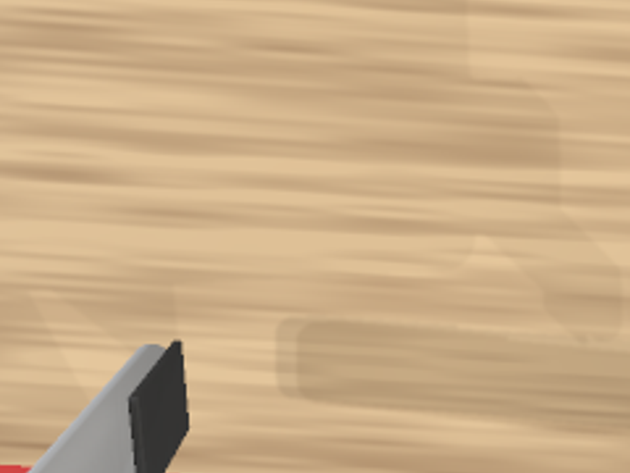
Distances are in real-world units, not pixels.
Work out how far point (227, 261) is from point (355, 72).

0.041 metres.

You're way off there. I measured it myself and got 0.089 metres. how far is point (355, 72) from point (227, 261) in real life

0.089 metres.

